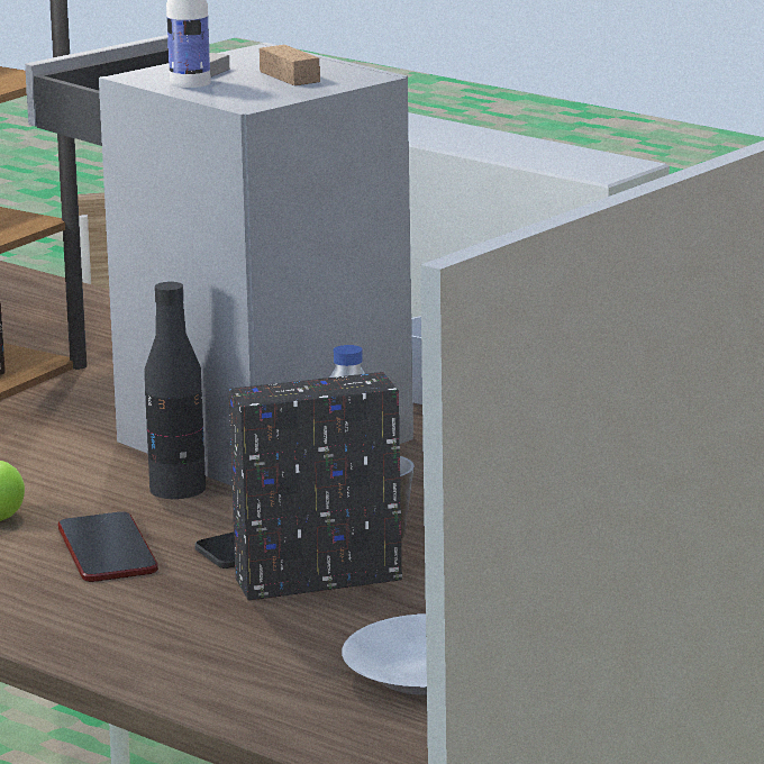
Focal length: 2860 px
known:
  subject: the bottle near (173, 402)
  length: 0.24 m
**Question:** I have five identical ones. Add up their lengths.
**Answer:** 1.2 m

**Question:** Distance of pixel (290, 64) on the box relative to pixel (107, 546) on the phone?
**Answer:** 0.56 m

